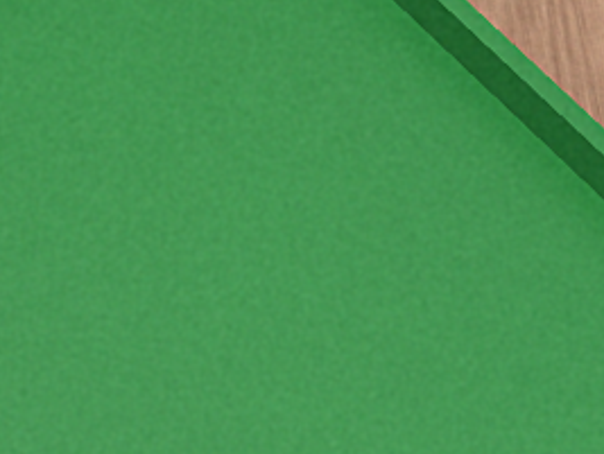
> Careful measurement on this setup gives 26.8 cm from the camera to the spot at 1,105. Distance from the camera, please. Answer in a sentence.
It's 26.8 cm away.
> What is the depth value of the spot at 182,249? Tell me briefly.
26.1 cm from the camera.
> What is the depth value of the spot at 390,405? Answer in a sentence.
The camera is 25.4 cm from the spot at 390,405.
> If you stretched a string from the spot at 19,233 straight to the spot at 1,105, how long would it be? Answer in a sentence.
I get 2.3 cm.
